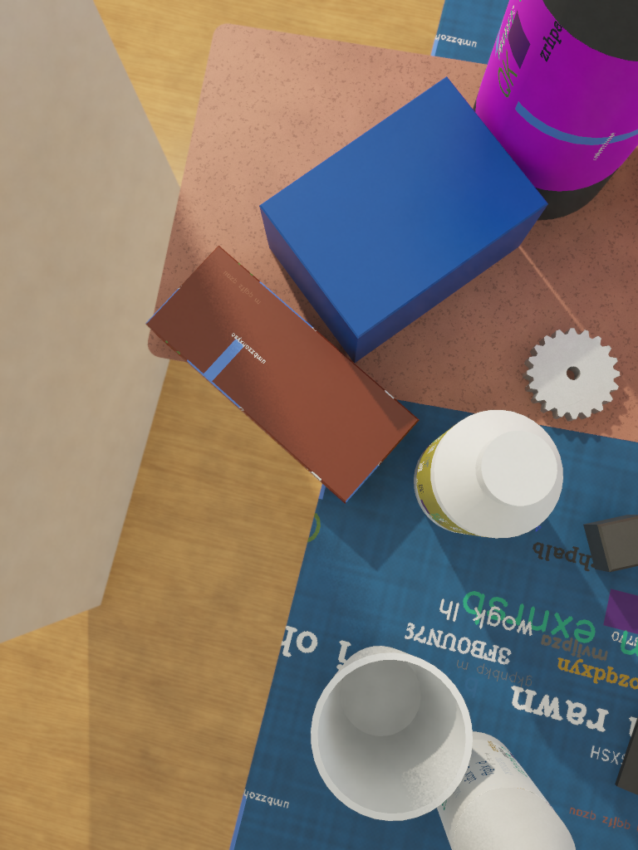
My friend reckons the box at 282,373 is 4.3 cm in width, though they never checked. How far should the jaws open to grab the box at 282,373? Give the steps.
Distance from the camera ≈ 40.5 cm
Opposite edges: (245, 413), (317, 332)
Apparent size = √((317 − 245)² + (413 − 332)²) = 108 px
Focal length ≈ 760 px
Physical size = distance from the camera × apparent size / focal length = 40.5 × 108 / 760 = 5.8 cm
